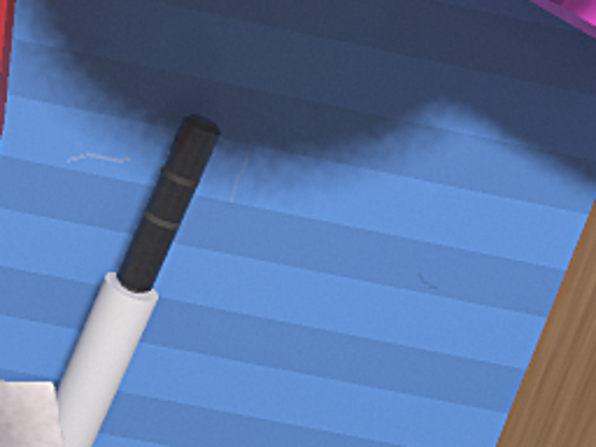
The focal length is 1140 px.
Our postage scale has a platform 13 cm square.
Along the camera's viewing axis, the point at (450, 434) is 21 cm out.
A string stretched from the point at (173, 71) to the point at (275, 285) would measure 4 cm.
